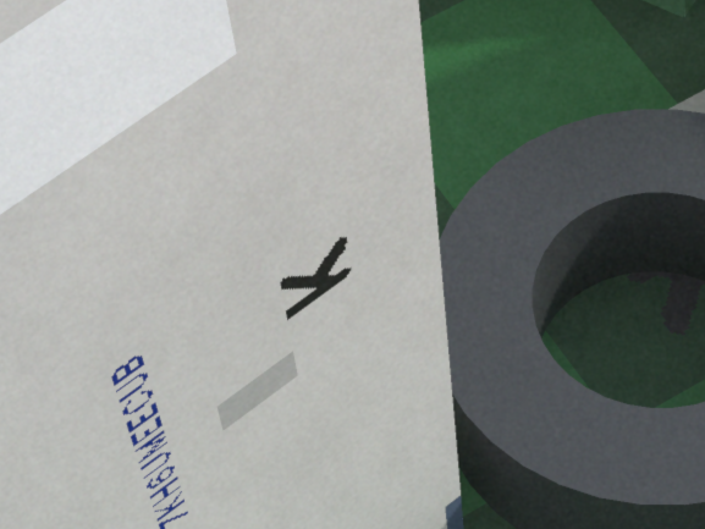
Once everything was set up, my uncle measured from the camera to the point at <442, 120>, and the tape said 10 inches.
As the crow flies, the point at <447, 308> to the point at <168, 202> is 2.9 inches.
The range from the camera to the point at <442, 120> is 10 inches.
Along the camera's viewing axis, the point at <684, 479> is 8.4 inches out.
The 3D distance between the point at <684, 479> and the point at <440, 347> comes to 1.2 inches.
